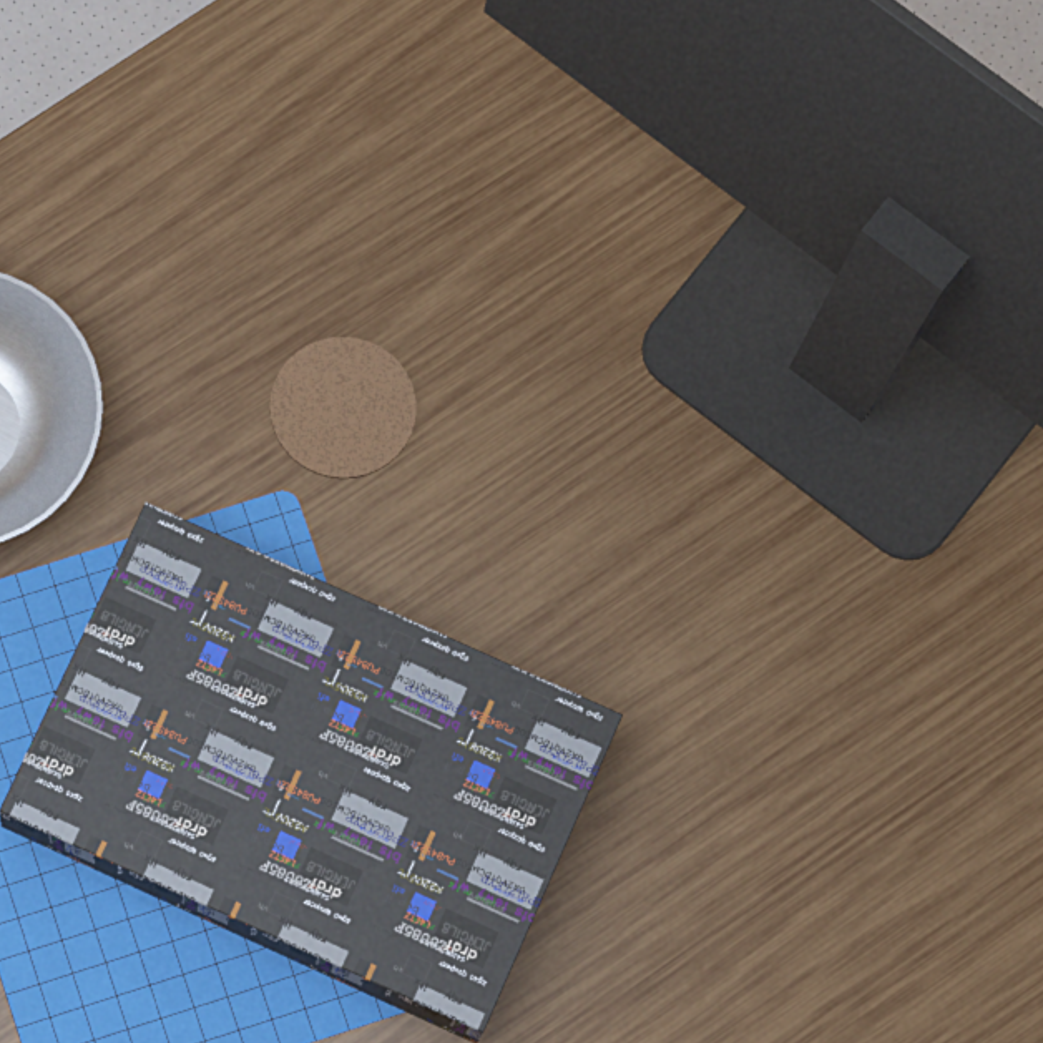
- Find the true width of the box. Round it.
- Close to 0.2 metres.
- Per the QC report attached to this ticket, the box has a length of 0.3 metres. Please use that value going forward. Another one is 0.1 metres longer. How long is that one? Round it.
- Going by the figure you gave, it's 0.4 metres.
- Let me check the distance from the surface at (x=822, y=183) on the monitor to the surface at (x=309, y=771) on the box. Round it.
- Straight line: 0.4 metres.
